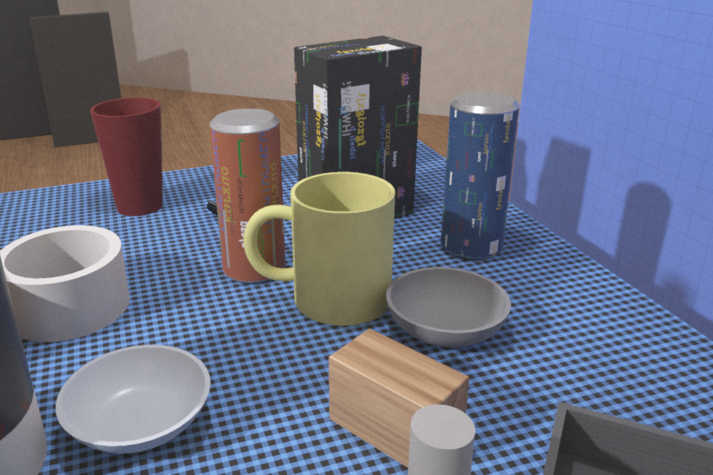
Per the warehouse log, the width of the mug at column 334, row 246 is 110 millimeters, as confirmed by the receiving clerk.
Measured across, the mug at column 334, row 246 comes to 110 millimeters.
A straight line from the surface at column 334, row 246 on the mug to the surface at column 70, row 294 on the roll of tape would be 188 millimeters long.
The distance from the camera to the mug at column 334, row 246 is 460 millimeters.
